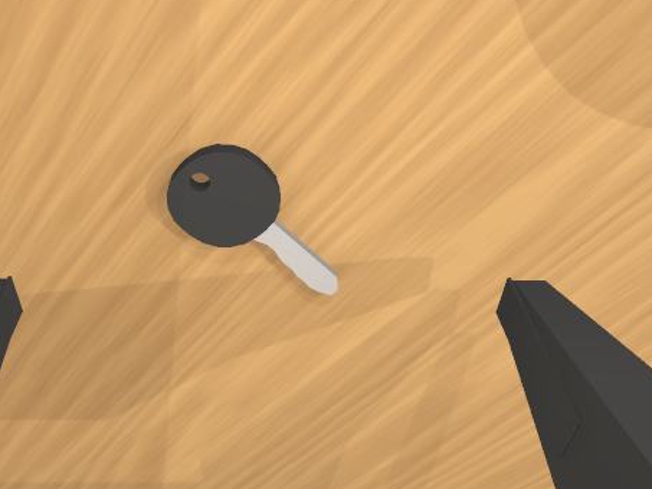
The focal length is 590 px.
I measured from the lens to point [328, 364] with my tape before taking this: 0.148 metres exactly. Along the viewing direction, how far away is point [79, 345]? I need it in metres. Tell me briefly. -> It's 0.136 metres away.
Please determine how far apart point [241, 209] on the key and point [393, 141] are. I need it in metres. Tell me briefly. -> 0.032 metres
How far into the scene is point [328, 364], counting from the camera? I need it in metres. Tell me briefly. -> Based on your figure, 0.148 metres.
